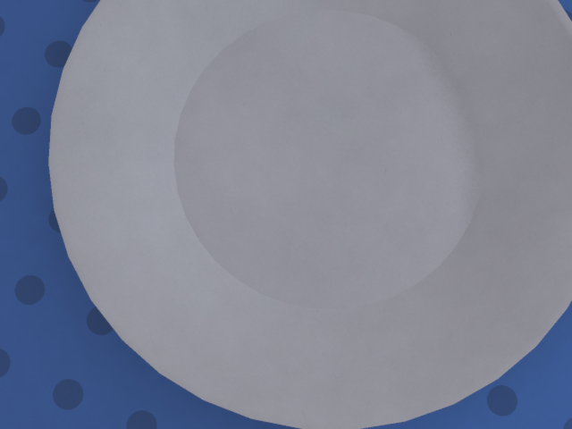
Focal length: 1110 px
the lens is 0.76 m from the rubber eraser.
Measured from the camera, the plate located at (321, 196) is 0.429 m away.
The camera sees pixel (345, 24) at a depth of 0.444 m.
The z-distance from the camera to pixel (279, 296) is 0.421 m.
